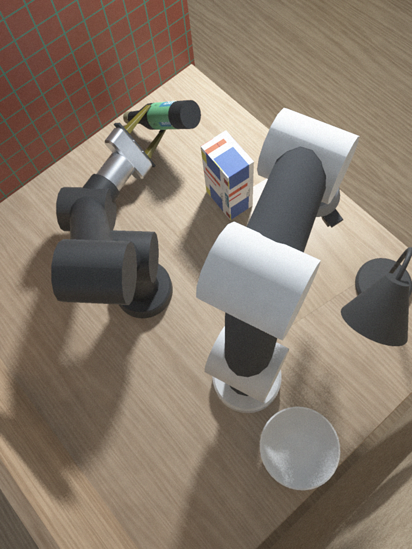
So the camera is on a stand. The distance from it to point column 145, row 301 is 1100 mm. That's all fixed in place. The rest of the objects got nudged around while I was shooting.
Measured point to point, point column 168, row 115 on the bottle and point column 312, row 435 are 722 mm apart.
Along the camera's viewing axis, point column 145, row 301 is 1100 mm out.
